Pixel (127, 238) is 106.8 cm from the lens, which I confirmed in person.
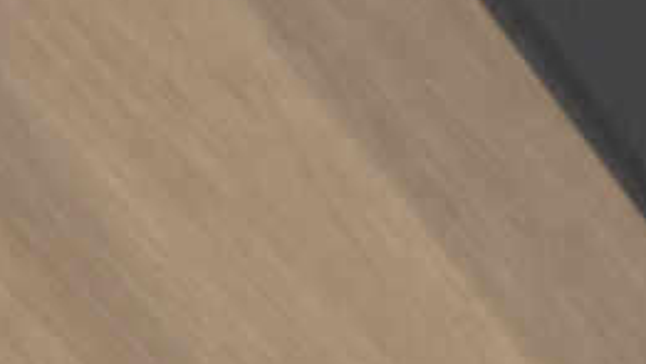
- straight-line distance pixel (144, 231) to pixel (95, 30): 22.1 cm
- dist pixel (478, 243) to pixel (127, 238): 39.6 cm
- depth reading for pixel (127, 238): 106.8 cm
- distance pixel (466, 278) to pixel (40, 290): 48.7 cm
